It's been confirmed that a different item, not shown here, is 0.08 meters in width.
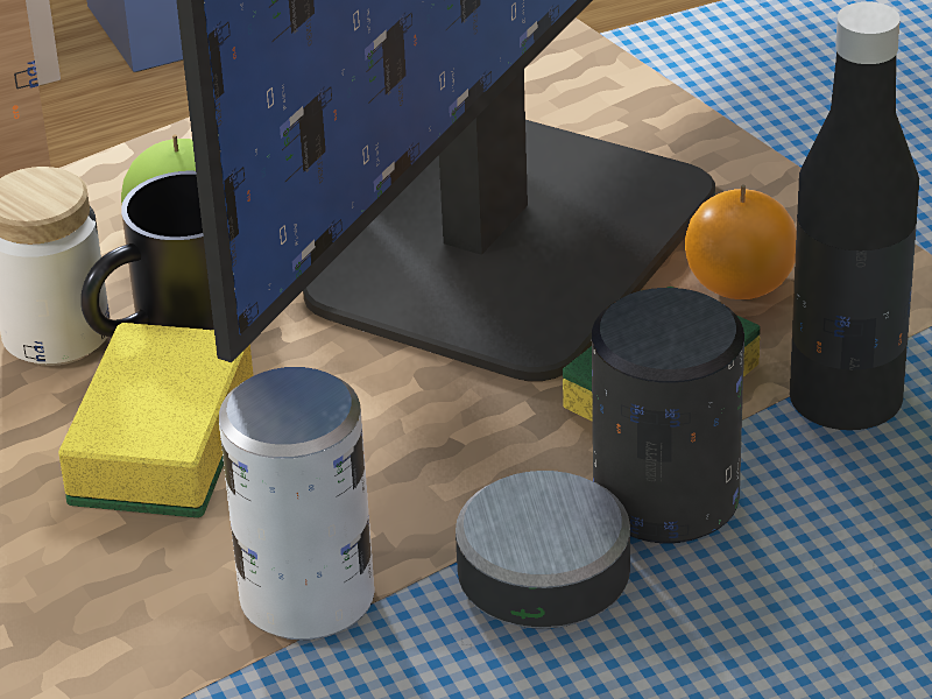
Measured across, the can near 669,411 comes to 0.07 meters.
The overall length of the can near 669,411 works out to 0.13 meters.
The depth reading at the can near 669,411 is 1.33 meters.
